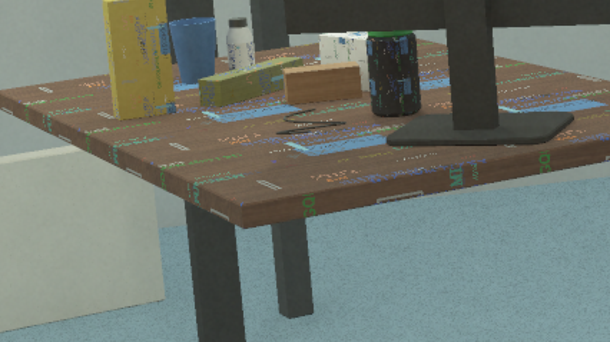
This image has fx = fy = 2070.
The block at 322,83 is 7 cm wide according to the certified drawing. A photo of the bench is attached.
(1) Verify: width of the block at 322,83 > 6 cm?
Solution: yep
